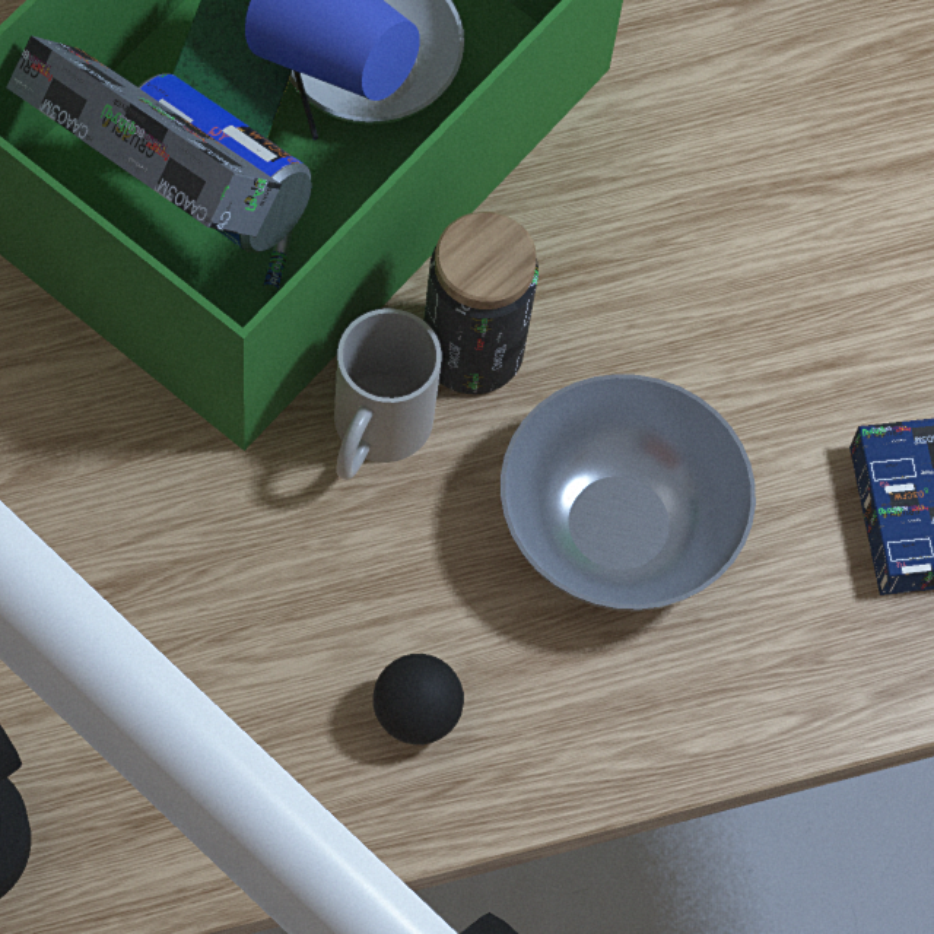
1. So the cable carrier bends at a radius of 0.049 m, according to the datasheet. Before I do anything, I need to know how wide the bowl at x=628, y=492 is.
0.16 m
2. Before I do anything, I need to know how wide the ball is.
0.06 m
